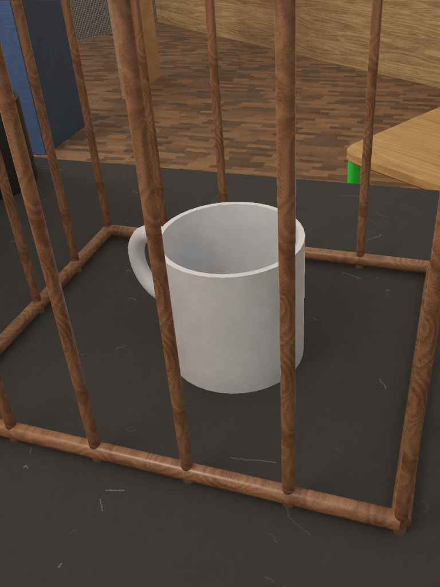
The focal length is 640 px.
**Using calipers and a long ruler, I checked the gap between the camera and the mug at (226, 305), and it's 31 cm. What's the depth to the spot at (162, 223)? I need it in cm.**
46.7

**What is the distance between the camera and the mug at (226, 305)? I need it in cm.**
31

